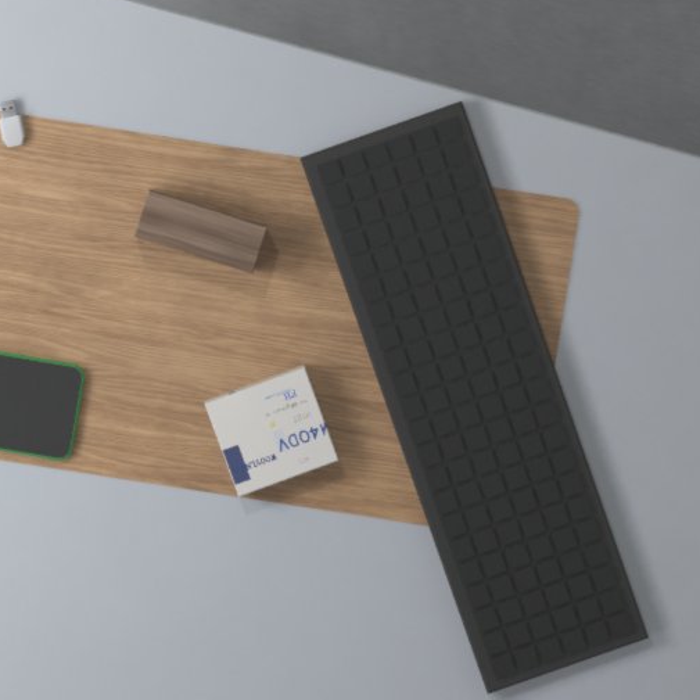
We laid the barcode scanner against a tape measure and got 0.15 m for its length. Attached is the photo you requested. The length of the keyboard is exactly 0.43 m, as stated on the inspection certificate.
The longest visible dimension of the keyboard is 0.43 m.
